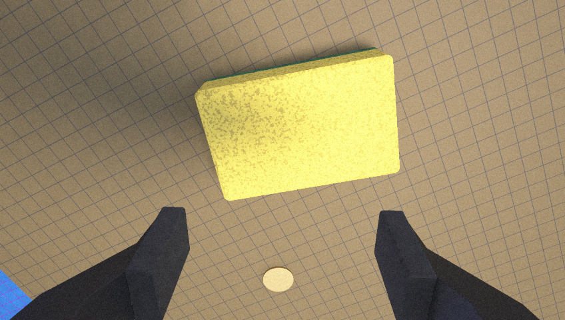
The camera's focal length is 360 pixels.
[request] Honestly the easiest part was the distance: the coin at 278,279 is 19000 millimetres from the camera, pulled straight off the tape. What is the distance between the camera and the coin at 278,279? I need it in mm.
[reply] 19000 millimetres can't be right. It looks like about 280 millimetres.
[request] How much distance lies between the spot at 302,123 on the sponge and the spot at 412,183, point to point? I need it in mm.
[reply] 101 millimetres
